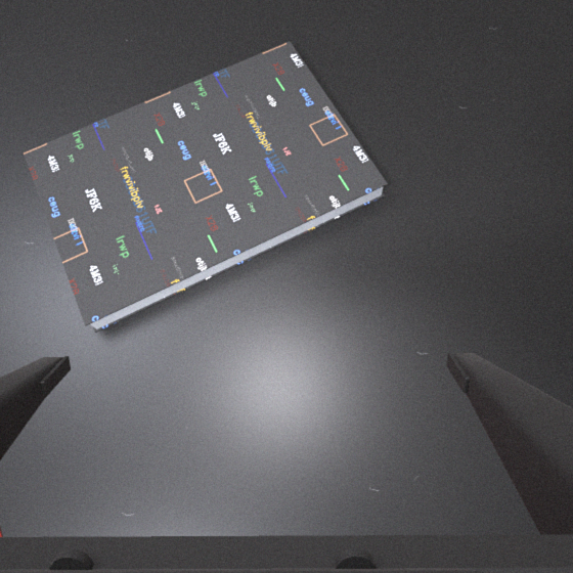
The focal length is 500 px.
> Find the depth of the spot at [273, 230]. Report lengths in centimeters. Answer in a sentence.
I'd say 34.5 cm.
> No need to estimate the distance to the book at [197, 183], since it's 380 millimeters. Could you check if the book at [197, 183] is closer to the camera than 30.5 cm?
no
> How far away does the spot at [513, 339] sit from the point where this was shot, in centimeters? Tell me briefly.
34.2 cm from the camera.
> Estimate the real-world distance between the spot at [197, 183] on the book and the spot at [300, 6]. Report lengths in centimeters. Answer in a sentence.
It comes to 21.7 cm.
